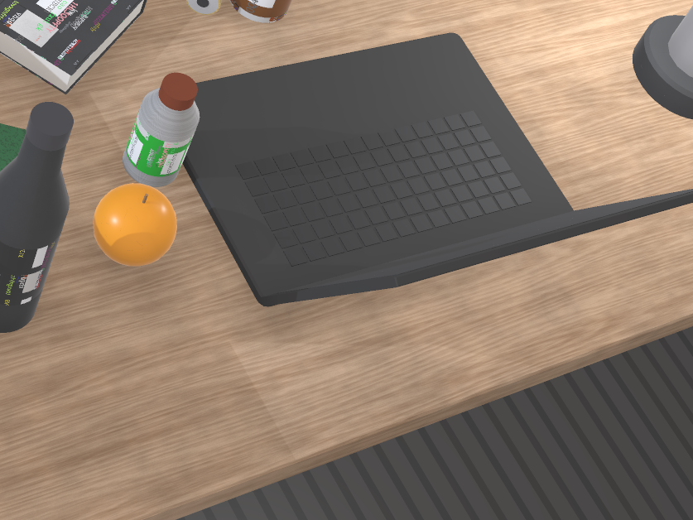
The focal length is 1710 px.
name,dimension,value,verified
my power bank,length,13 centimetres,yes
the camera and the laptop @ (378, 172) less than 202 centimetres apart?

yes

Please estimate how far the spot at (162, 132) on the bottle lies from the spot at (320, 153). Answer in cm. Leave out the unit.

18

